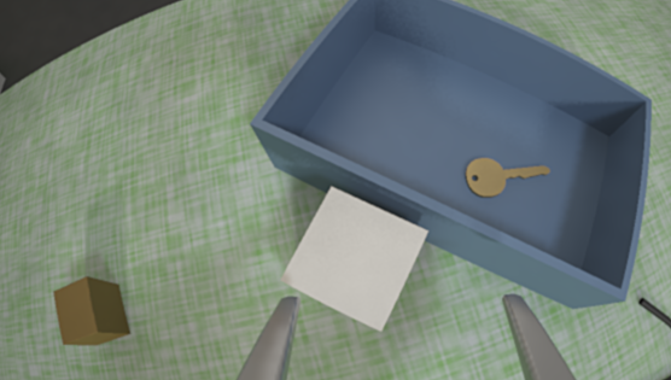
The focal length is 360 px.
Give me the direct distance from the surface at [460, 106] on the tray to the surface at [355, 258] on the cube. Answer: Approx. 4.9 inches
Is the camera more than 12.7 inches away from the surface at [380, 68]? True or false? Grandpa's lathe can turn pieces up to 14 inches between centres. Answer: False
